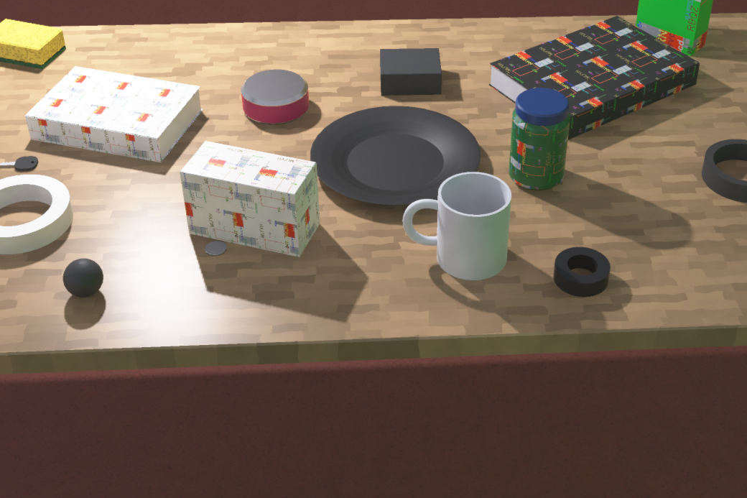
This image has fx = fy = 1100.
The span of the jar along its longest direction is 0.12 m.
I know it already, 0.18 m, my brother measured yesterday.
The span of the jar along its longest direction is 0.18 m.
